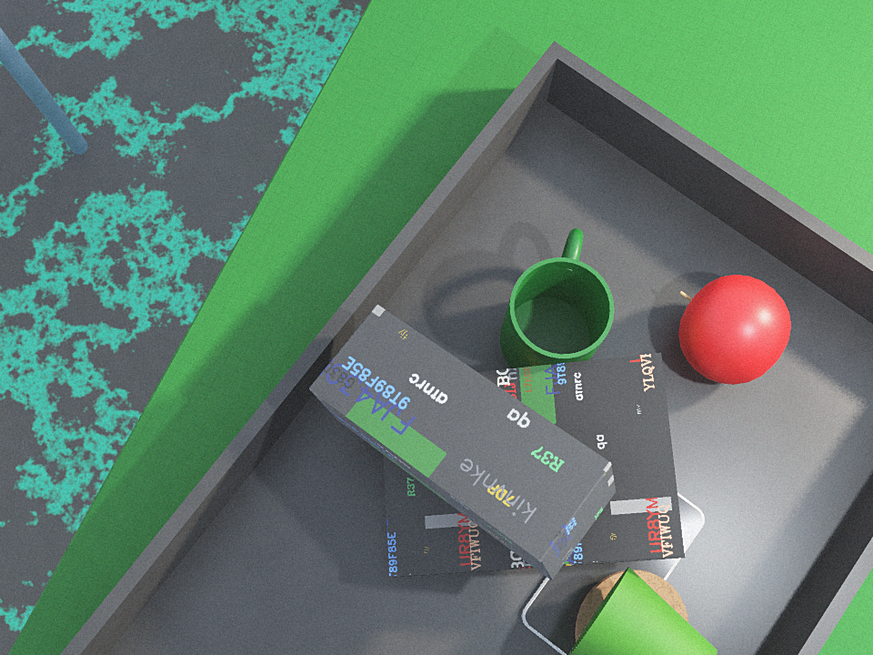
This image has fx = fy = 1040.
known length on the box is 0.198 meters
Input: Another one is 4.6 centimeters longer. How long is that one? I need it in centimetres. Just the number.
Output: 24.4
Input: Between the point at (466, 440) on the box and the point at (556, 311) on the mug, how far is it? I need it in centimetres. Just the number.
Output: 20
